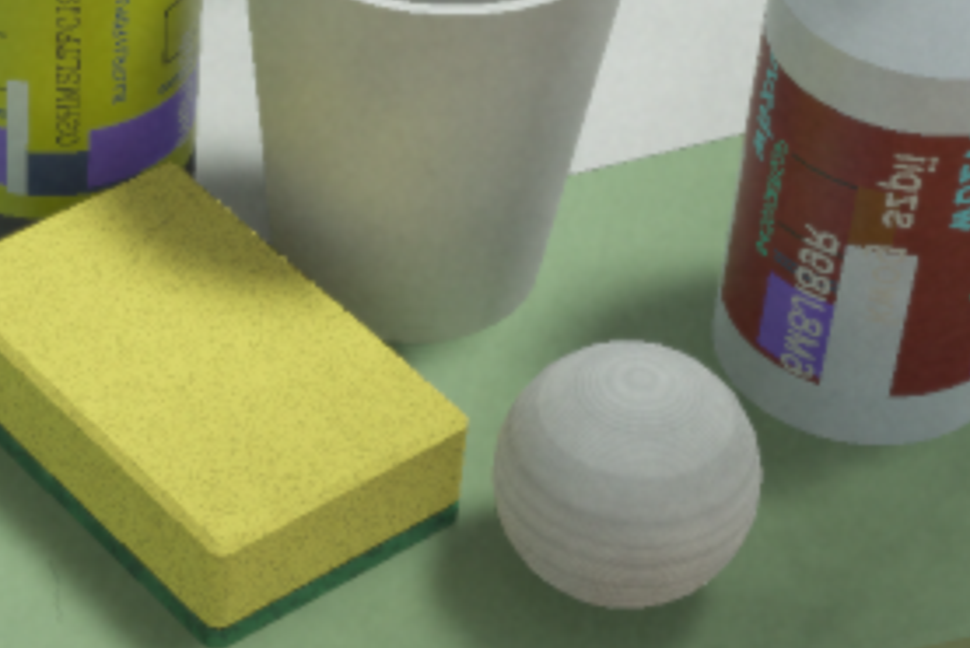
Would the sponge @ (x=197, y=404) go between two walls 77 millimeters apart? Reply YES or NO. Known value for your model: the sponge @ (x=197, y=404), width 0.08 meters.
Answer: NO
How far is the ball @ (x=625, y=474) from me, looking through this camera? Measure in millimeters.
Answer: 850
